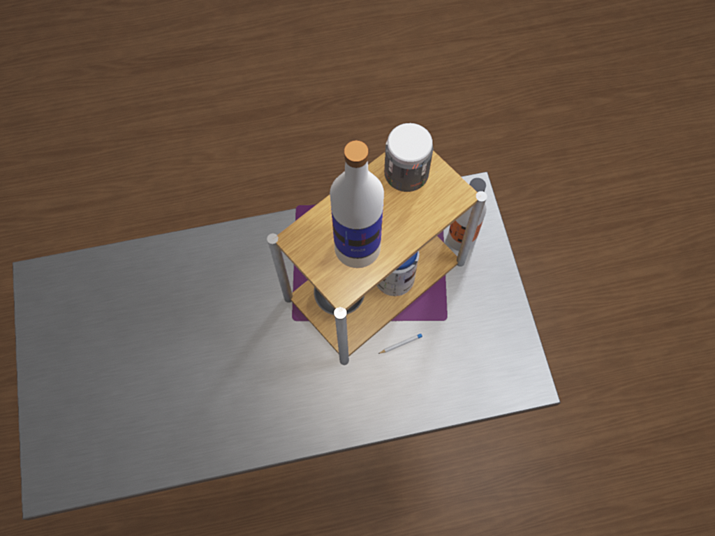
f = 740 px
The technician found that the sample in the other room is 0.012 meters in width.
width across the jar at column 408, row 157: 0.073 meters
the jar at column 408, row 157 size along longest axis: 0.115 meters
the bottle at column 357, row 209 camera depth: 1.017 meters
